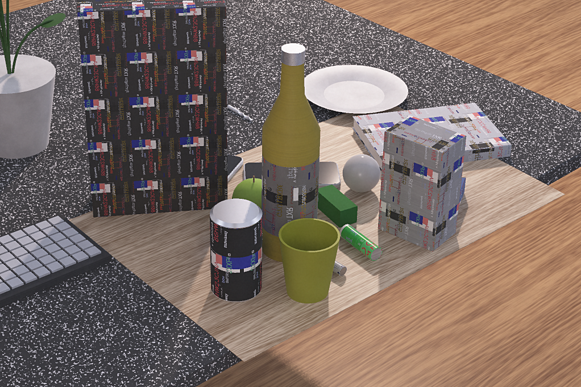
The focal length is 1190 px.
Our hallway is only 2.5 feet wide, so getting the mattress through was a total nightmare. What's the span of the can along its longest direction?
Approx. 0.4 feet

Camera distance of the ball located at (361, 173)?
Approx. 5.7 feet

